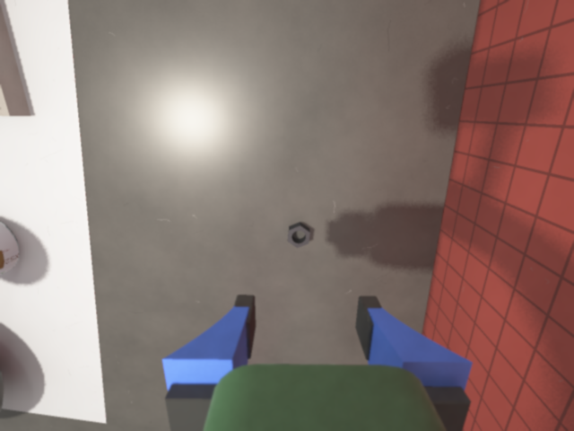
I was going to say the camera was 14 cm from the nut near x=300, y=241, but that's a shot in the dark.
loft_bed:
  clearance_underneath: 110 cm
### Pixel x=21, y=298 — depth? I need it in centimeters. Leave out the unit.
29.2

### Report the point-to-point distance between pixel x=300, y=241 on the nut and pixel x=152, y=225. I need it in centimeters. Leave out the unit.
14.1

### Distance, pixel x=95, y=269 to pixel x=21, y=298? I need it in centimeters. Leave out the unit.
9.6

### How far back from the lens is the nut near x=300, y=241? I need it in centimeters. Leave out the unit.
25.3

